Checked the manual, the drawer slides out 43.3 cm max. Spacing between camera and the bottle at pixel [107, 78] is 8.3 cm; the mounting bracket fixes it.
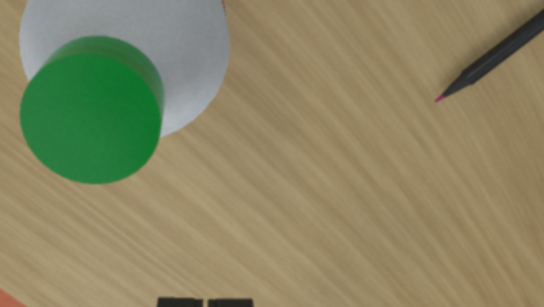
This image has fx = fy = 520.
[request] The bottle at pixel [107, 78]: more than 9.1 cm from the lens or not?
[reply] no
